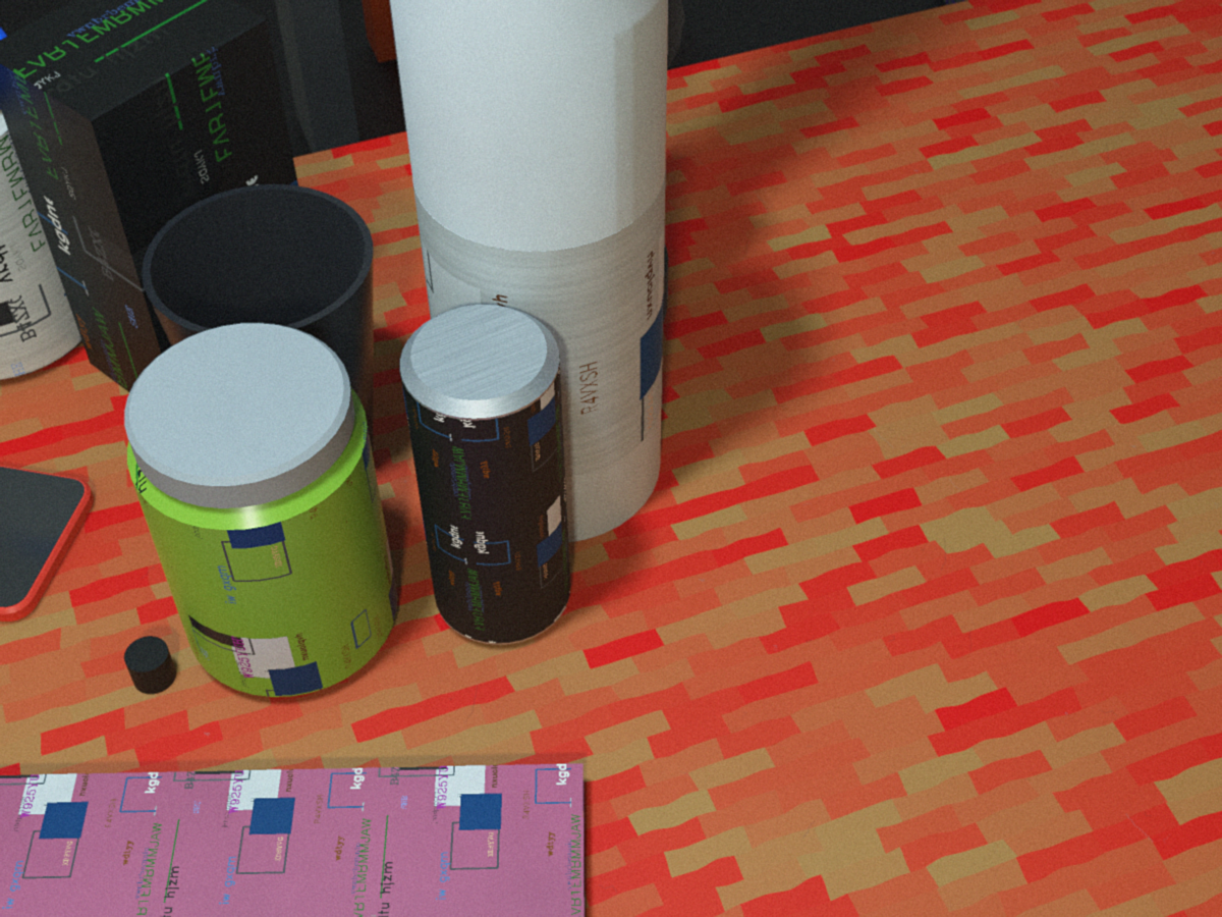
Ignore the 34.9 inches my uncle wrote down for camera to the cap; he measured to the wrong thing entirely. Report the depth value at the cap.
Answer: 23.9 inches
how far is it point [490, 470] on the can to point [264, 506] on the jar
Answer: 2.9 inches
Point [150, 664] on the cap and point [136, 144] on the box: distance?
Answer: 7.5 inches
